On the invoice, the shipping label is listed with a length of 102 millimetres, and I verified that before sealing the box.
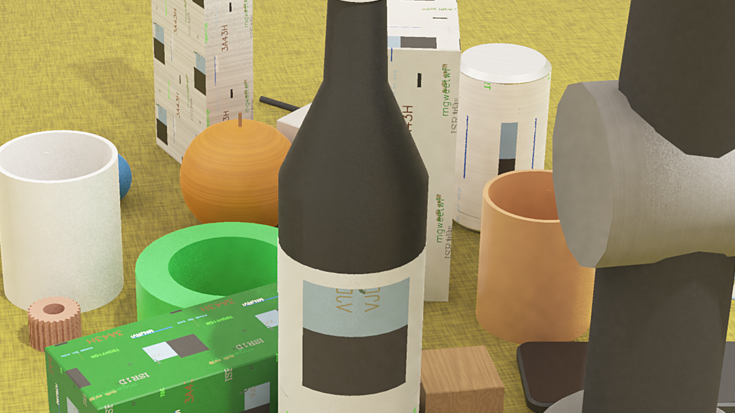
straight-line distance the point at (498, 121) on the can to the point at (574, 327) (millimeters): 163
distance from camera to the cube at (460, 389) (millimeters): 953
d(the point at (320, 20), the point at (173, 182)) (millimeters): 356
